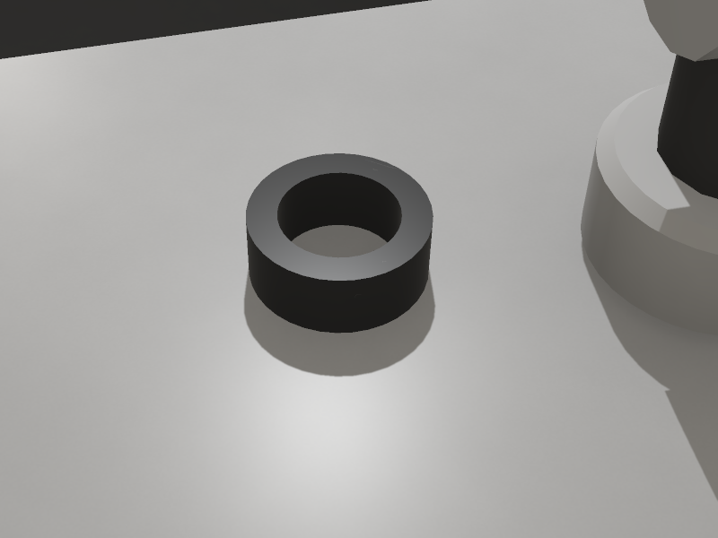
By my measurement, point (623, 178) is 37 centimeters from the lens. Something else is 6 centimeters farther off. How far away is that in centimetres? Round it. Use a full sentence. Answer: Going by the figure you gave, it's 43 centimeters.
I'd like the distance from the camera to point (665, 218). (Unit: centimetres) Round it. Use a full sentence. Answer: The z-distance from the camera to point (665, 218) is 36 centimeters.
